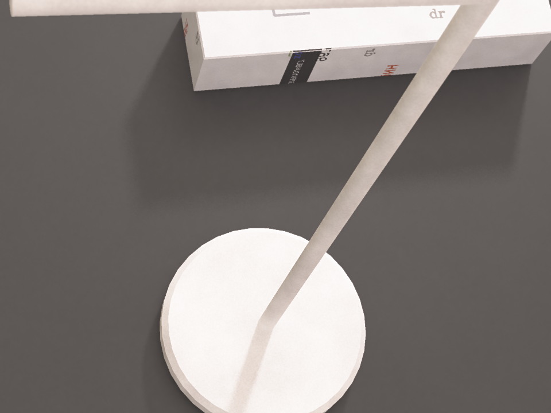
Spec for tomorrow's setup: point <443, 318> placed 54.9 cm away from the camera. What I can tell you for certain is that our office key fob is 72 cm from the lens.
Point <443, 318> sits 71.3 cm from the camera.
